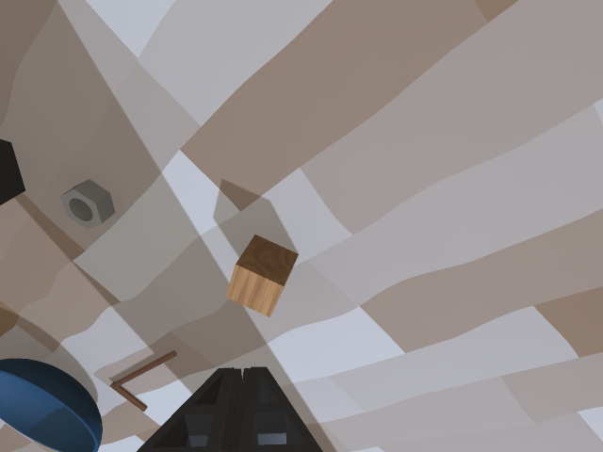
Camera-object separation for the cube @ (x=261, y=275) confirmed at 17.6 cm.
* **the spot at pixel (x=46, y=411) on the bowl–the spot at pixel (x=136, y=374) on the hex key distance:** 15.2 cm
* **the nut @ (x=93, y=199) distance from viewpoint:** 19.9 cm
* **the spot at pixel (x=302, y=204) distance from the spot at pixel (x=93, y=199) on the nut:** 10.6 cm
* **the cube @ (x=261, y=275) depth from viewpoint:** 17.6 cm
